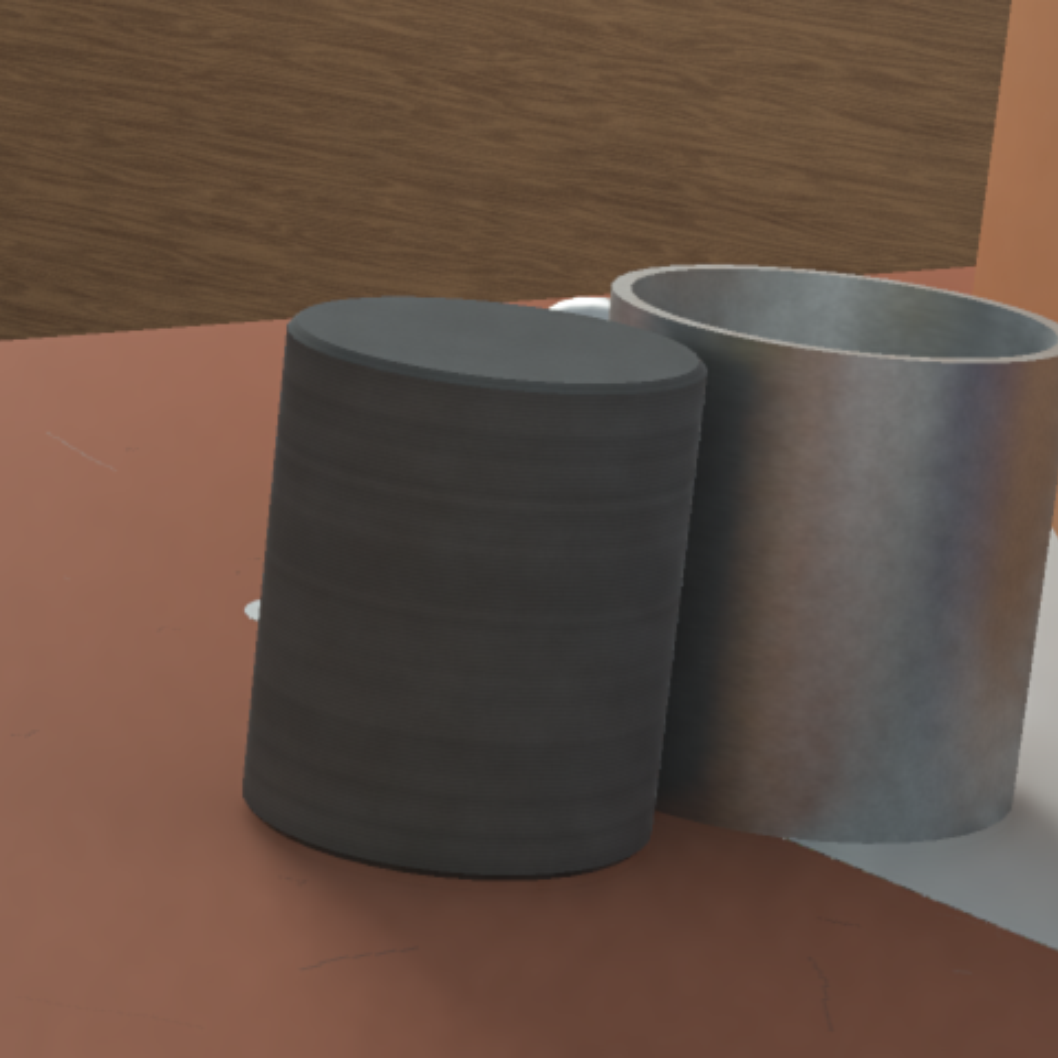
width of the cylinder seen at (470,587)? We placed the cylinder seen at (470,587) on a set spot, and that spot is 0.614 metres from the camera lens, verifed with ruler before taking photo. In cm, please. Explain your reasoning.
Depth = 61.4 cm (your figure)
Edge pixels: (262, 569), (677, 610)
Size in the image = √((677 - 262)² + (610 - 569)²) = 417 px
Focal length ≈ 4180 px
Real size = depth · size in the image / focal length = 61.4 · 417 / 4180 = 6.1 cm
